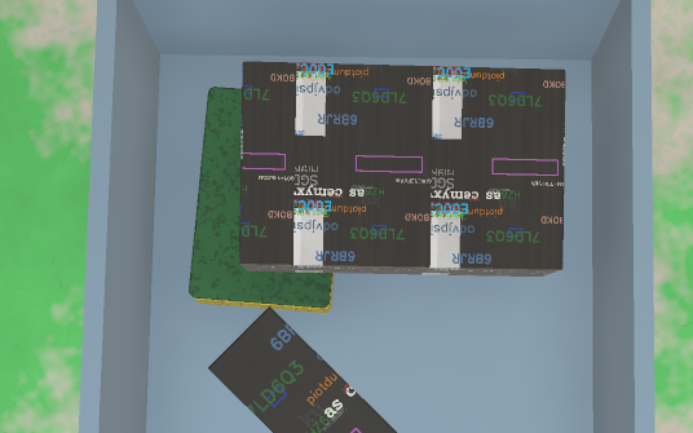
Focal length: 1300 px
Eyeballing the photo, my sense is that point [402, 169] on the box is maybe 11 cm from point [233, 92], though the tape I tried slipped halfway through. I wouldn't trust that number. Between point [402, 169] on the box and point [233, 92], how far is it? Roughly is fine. Just about 12 cm.
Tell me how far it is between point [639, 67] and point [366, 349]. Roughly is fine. Approximately 21 cm.
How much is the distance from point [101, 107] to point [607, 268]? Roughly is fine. It comes to 26 cm.
